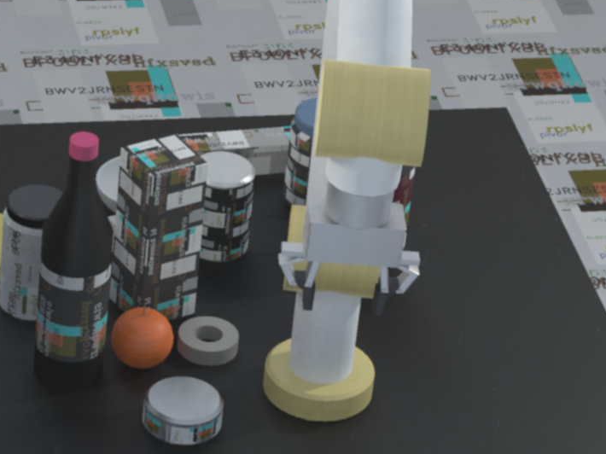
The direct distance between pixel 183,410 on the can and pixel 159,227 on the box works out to 0.23 m.
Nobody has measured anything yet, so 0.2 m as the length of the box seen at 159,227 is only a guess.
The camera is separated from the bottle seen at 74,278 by 3.65 m.
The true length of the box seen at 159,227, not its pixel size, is 0.19 m.
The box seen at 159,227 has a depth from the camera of 3.77 m.
